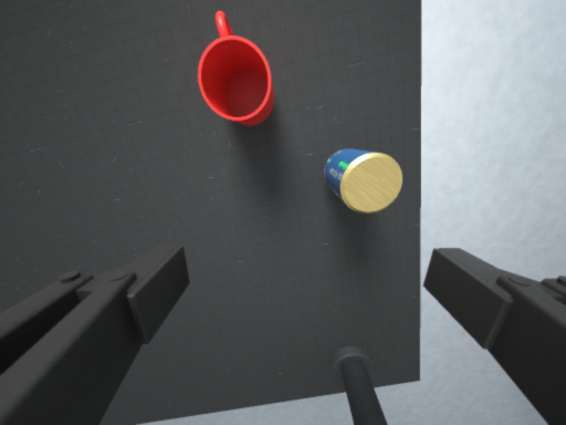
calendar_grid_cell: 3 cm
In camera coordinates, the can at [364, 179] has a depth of 24 cm.
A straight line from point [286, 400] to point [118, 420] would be 49 cm long.
